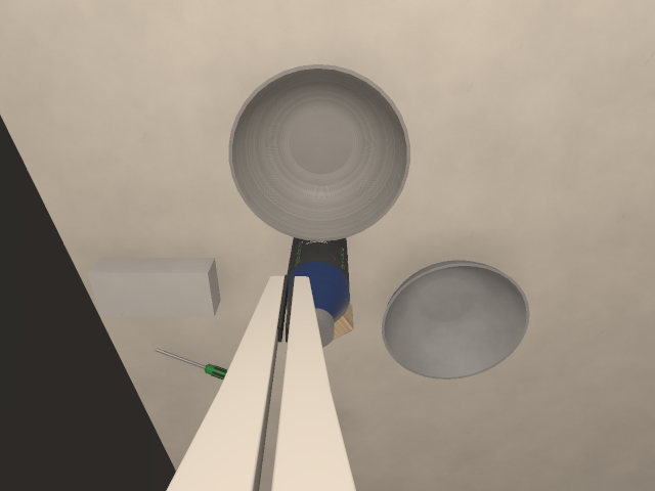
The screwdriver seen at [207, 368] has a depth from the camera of 0.557 metres.
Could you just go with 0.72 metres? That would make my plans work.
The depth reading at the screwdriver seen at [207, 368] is 0.557 metres.
